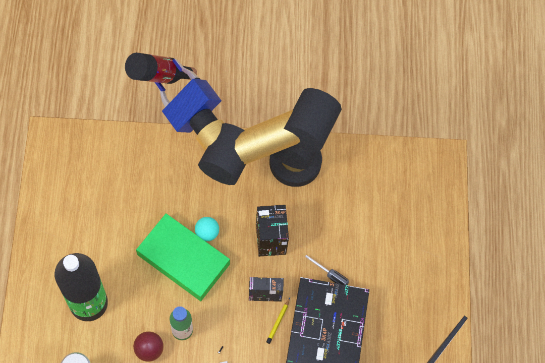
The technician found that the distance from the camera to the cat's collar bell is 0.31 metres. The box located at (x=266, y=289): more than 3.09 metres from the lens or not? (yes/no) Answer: No.
